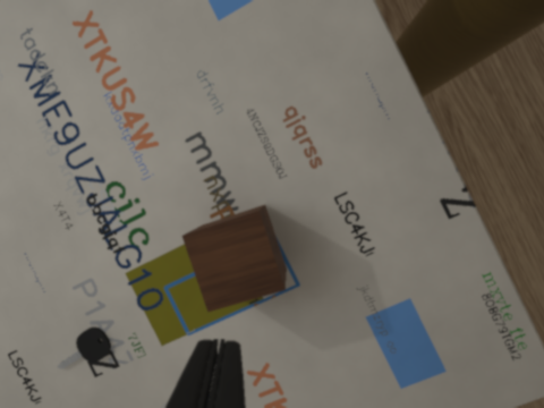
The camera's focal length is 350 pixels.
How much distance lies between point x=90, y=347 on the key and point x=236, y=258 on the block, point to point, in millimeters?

157 millimeters

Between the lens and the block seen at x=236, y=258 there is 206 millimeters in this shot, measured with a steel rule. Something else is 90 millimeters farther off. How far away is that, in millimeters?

296 millimeters

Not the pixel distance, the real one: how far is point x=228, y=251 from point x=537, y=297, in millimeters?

1089 millimeters

